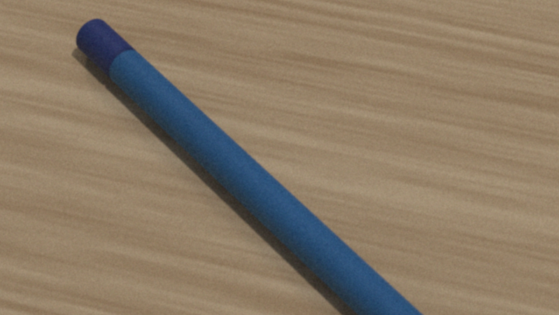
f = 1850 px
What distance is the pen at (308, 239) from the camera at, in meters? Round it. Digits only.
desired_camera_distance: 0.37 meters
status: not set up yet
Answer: 0.33
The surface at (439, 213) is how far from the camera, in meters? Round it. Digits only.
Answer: 0.35
